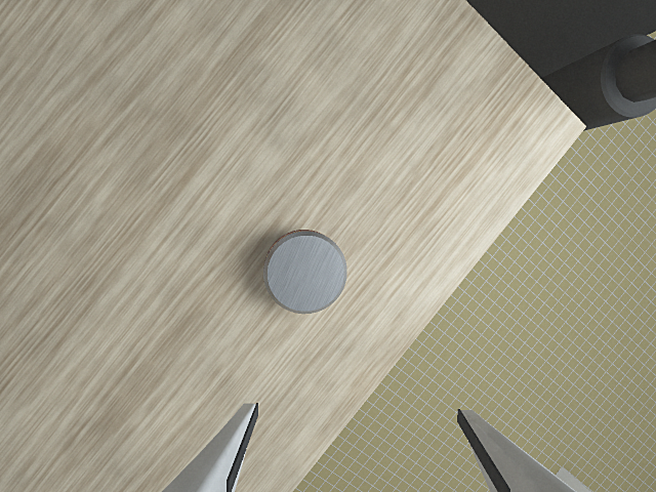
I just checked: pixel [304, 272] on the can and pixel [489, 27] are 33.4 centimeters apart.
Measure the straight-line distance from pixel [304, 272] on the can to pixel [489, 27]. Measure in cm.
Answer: Straight line: 33.4 centimeters.
